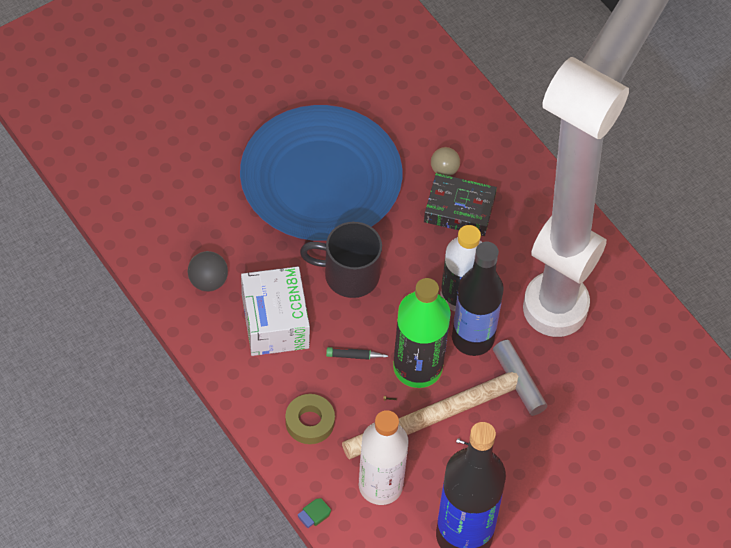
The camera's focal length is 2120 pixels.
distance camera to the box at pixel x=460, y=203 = 3.05 m
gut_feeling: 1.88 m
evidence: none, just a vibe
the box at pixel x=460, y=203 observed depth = 3.05 m
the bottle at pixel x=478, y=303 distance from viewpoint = 2.84 m
